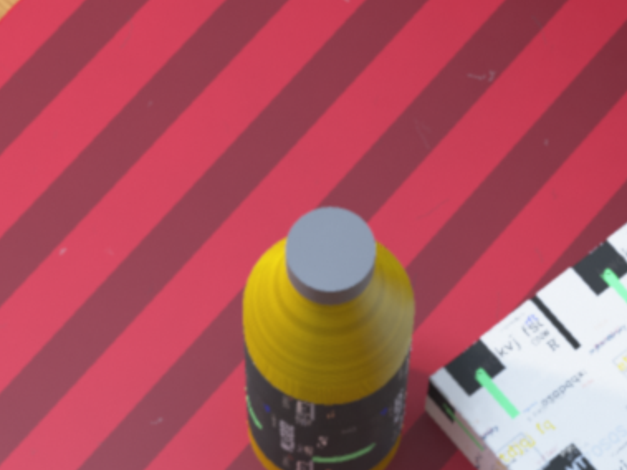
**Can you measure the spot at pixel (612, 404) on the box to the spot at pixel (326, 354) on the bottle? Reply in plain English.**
It comes to 149 millimeters.

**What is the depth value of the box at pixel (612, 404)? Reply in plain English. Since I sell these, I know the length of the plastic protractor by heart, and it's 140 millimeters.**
1188 millimeters, roughly.

